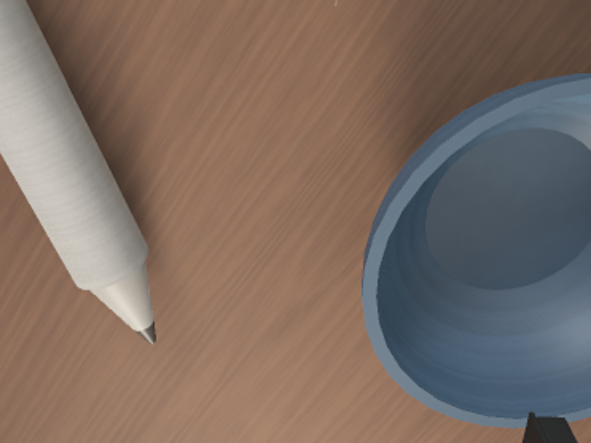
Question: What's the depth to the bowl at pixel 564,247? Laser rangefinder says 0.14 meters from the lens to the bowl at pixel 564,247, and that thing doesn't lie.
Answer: 0.14 meters

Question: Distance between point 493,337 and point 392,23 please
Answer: 0.063 meters

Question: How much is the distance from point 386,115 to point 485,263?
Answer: 0.036 meters

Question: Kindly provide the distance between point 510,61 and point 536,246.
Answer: 0.036 meters

